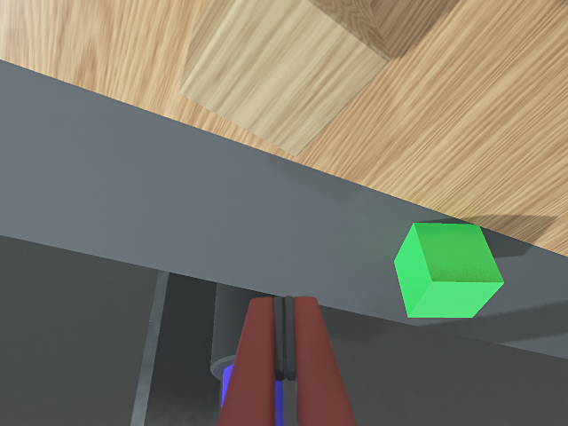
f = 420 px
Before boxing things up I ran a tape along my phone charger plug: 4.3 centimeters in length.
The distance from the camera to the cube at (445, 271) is 27.4 centimeters.
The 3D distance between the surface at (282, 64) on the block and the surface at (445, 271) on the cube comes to 19 centimeters.
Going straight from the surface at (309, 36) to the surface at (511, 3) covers 10.8 centimeters.
